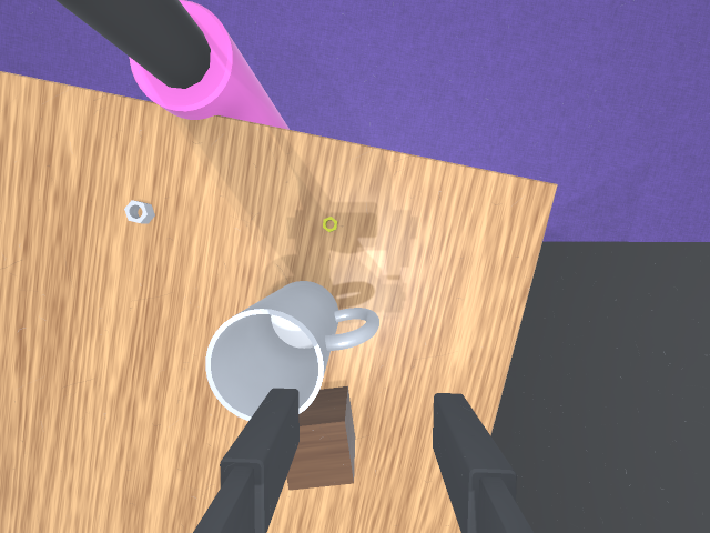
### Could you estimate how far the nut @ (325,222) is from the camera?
25.8 centimetres

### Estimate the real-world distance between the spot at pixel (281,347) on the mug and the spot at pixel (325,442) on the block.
8.8 centimetres

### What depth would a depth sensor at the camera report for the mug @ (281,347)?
26 centimetres

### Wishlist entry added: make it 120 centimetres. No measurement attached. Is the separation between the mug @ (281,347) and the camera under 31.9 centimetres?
yep

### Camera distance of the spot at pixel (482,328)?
27.1 centimetres

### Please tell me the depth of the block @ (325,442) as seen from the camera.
22.6 centimetres

